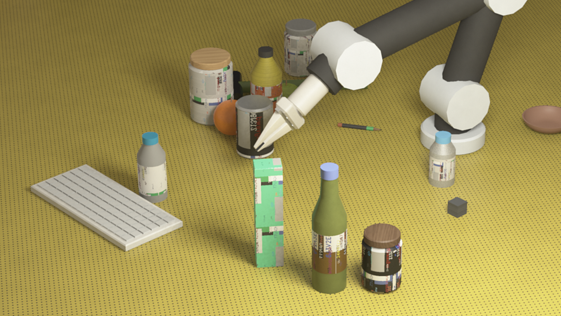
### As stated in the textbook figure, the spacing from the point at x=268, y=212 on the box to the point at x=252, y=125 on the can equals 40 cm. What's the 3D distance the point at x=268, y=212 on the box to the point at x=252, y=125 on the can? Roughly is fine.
40 cm

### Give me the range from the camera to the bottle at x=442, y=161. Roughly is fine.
314 cm

